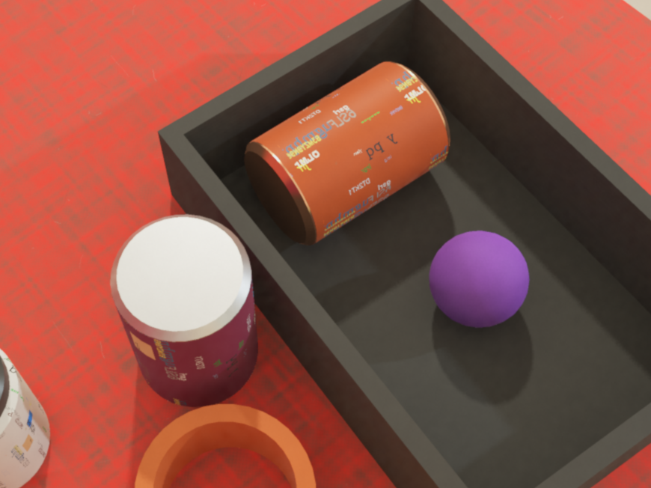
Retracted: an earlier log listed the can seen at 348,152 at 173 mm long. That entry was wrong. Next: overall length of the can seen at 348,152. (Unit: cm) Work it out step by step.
Depth ≈ 62.0 cm
Endpoints: (262, 204), (436, 99)
Size in the image = √((436 - 262)² + (204 - 99)²) = 203 px
Focal length ≈ 1000 px
Real size = depth · size in the image / focal length = 62.0 · 203 / 1000 = 12.6 cm
